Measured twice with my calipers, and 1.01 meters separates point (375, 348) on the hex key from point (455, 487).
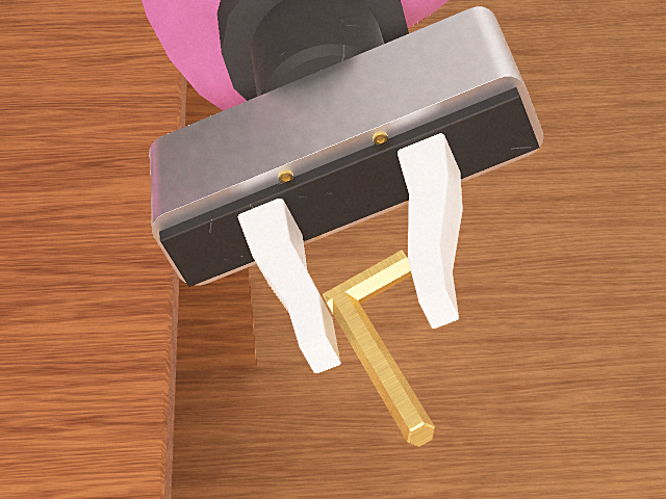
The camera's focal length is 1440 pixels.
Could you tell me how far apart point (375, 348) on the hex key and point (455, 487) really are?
1.01 meters
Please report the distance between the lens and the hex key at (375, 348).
about 0.373 meters
